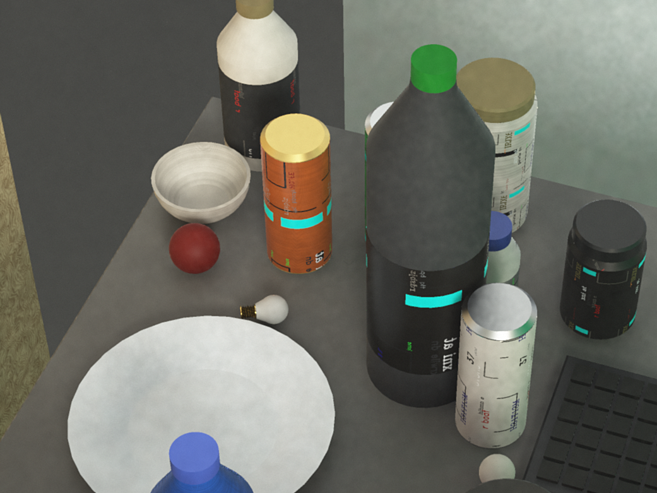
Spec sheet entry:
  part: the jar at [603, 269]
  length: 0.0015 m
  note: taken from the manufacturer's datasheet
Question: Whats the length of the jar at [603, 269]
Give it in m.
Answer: It looks closer to 0.11 m, so I'd double-check that 0.0015 m.

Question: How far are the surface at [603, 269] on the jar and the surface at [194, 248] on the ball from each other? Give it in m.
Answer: ~0.32 m

